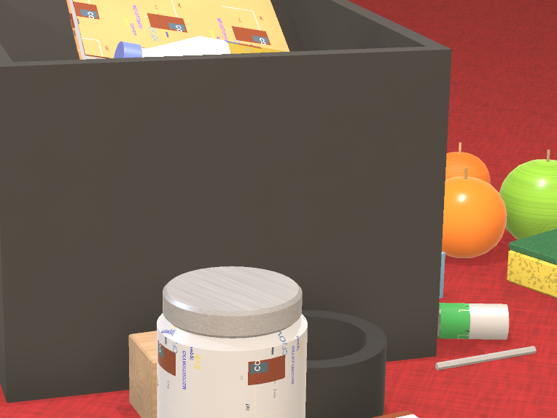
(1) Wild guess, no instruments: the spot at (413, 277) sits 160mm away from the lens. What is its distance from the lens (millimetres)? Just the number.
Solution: 1047
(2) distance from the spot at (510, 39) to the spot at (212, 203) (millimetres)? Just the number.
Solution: 1373
